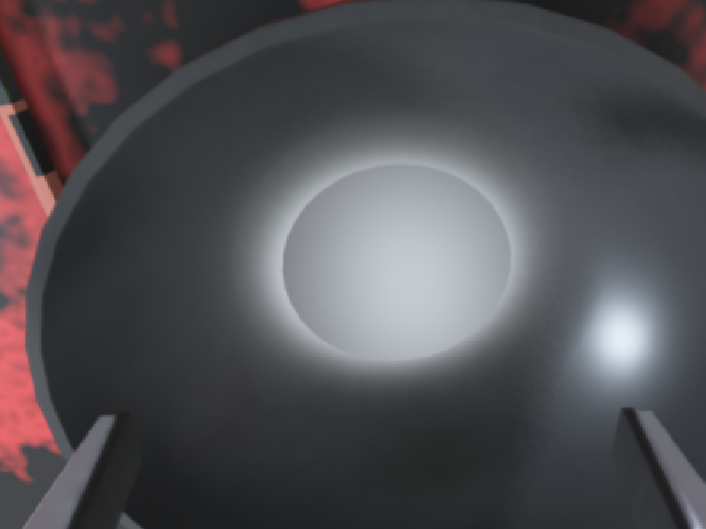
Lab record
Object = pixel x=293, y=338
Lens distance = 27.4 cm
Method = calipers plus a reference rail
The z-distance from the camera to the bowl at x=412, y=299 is 26.7 cm.
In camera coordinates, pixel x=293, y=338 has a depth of 27.4 cm.
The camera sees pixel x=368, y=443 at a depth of 28.6 cm.
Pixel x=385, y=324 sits 27.2 cm from the camera.
